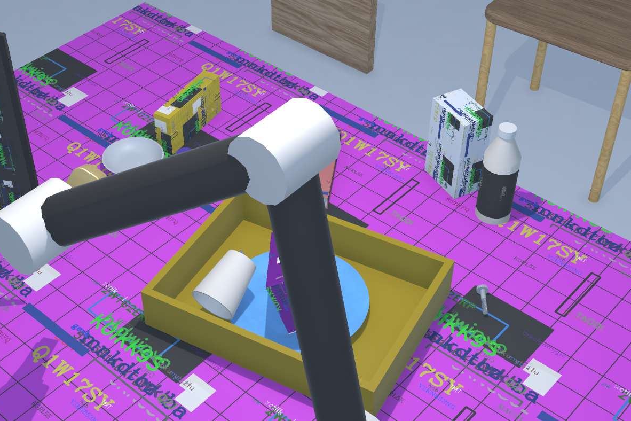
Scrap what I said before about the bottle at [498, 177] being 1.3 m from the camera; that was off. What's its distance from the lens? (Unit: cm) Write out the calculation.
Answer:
True size ≈ 6.0 cm
Opposite edges: (481, 170), (517, 176)
Apparent size = √((517 - 481)² + (176 - 170)²) = 36 px
Focal length ≈ 1000 px
Distance from the camera = focal length · true size / apparent size = 1000 · 6.0 / 36 = 166.7 cm
